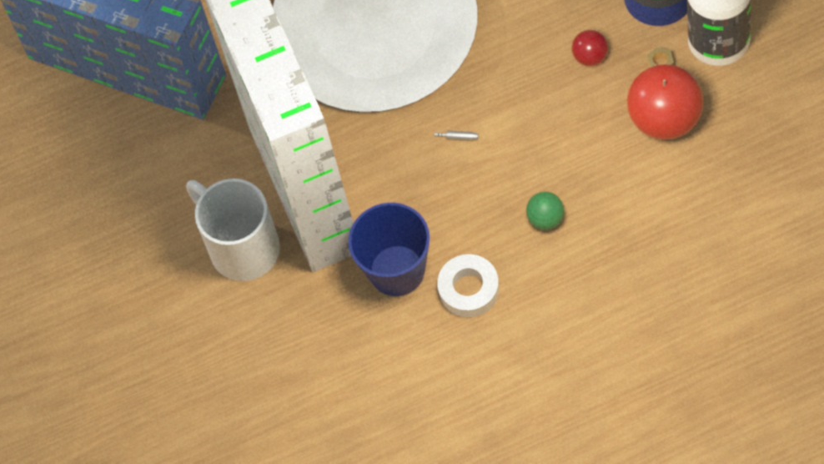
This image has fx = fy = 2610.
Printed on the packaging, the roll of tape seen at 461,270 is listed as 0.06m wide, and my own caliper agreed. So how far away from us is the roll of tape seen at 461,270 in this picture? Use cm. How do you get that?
Real size = 6.0 cm (given)
Opposite edges: (438, 291), (497, 280)
Apparent size = √((497 - 438)² + (291 - 280)²) = 60 px
Distance from the camera = focal length · real size / apparent size = 2610 · 6.0 / 60 = 261.0 cm
